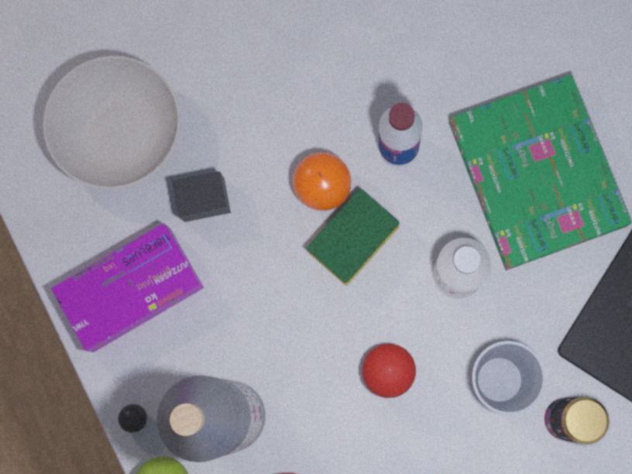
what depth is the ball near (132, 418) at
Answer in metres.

1.271 m

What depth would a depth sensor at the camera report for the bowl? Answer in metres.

1.358 m

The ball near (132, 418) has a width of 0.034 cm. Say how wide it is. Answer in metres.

That 0.034 cm doesn't fit this picture. I'd estimate 0.034 m.

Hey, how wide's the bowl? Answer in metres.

0.169 m

